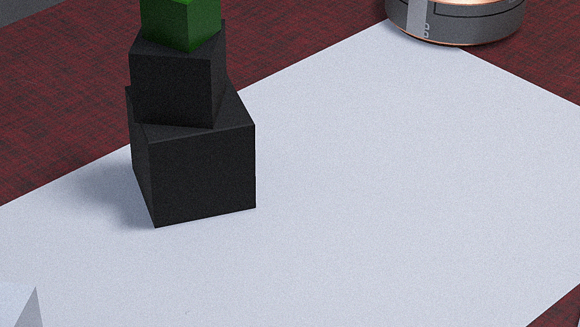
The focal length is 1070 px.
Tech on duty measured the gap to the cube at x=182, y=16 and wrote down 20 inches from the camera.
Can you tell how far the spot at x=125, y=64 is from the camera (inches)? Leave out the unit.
27
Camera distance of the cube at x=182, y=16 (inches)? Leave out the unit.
20
